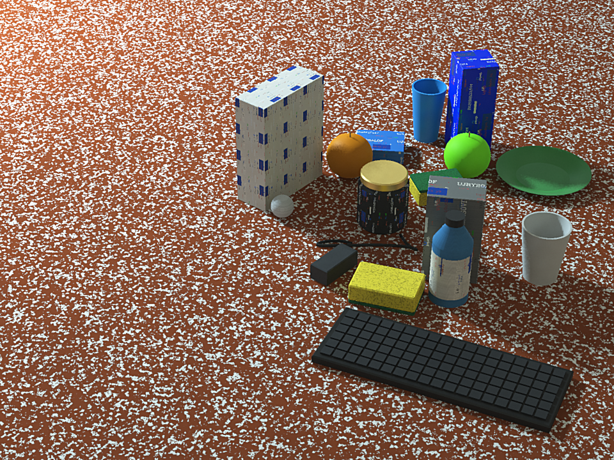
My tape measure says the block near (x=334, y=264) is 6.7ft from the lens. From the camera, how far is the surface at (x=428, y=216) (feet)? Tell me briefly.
Depth: 6.5ft.
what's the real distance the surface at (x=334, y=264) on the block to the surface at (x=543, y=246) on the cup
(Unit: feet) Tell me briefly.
Straight line: 1.1ft.
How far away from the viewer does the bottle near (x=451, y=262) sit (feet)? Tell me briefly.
6.4ft from the camera.
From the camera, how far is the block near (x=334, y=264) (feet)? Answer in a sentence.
The camera is 6.7ft from the block near (x=334, y=264).
